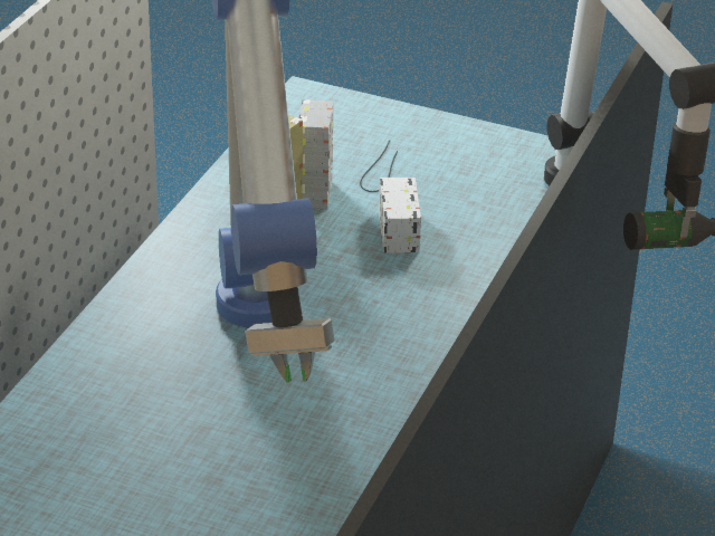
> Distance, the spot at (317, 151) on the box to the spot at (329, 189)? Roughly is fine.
0.1 m
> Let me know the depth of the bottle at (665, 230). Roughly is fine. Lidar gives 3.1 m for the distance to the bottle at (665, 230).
3.1 m
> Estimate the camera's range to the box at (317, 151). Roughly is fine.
3.3 m
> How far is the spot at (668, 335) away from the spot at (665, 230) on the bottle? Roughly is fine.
1.3 m
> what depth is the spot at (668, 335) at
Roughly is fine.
4.3 m
